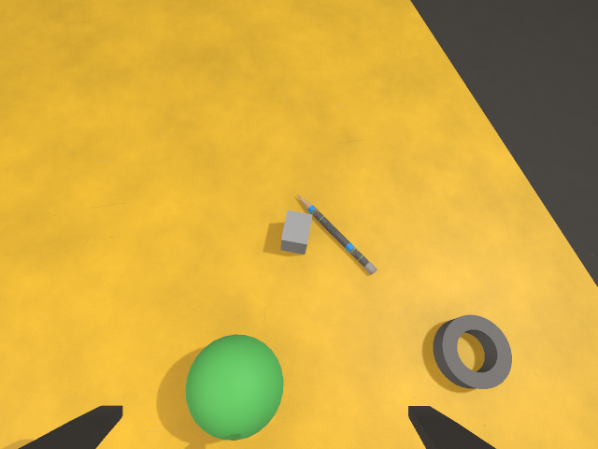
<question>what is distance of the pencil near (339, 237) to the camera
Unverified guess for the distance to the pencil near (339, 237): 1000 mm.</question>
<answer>roughly 333 mm</answer>
